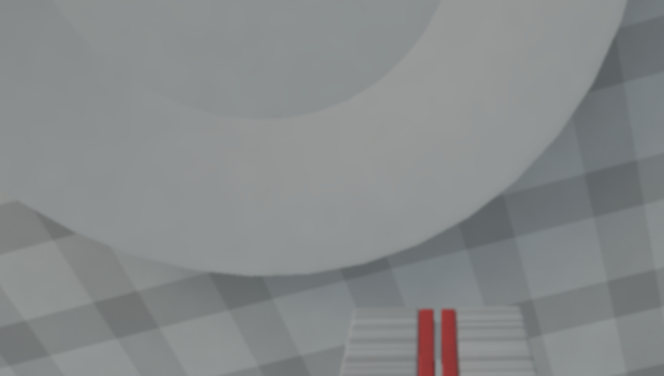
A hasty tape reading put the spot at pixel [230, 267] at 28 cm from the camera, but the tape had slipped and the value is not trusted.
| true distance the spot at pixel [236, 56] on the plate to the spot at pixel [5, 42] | 6.1 cm. |
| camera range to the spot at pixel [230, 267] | 24.5 cm. |
